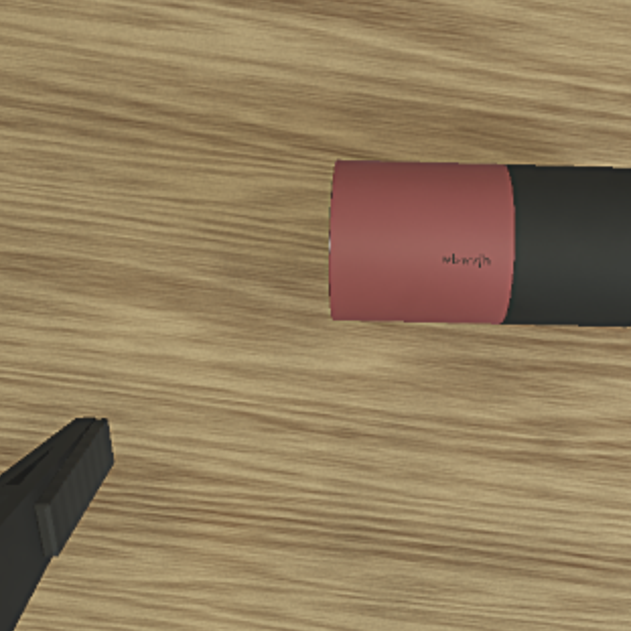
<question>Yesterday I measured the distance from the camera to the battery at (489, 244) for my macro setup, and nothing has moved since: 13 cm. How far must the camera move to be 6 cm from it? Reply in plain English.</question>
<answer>It works out to 7 cm.</answer>
